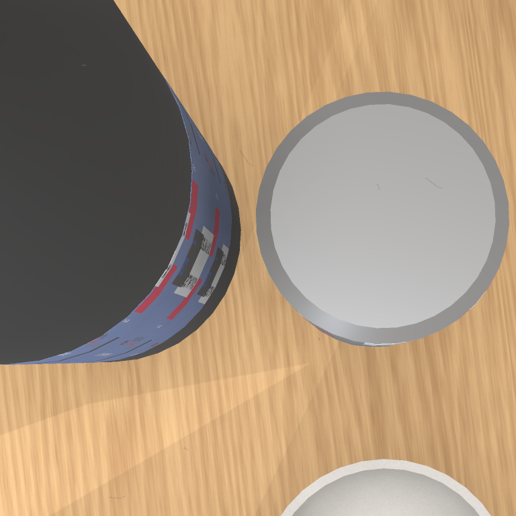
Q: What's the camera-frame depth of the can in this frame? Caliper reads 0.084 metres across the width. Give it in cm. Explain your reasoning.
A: Real size ≈ 8.4 cm (given)
Edges: (265, 264), (499, 171)
Size in the image = √((499 - 265)² + (264 - 171)²) = 252 px
Focal length ≈ 1420 px
Depth = focal length × real size / size in the image = 1420 × 8.4 / 252 = 47.3 cm
